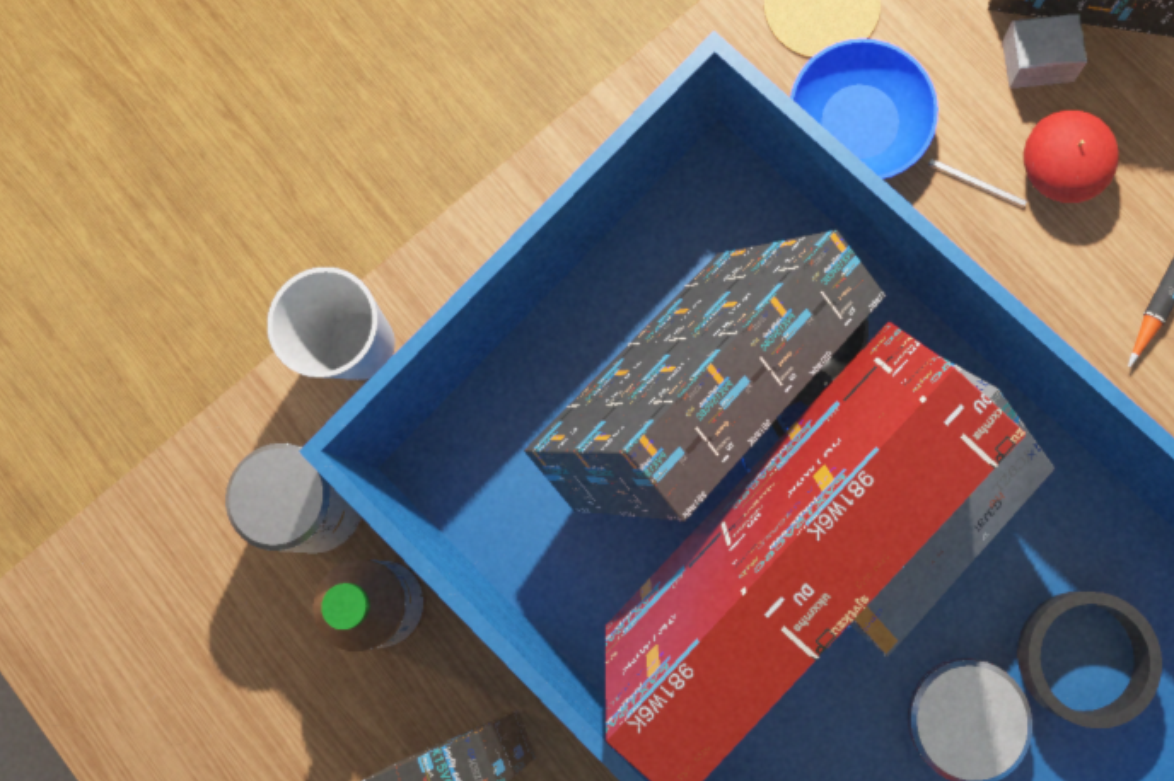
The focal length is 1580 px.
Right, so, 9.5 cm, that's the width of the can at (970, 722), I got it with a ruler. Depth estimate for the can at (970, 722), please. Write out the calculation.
Physical size = 9.5 cm (as stated)
Opposite edges: (924, 675), (1016, 767)
Size in the image = sqrt((1016 - 924)^2 + (767 - 675)^2) = 130 px
Distance = focal length * physical size / size in the image = 1580 * 9.5 / 130 = 115.5 cm
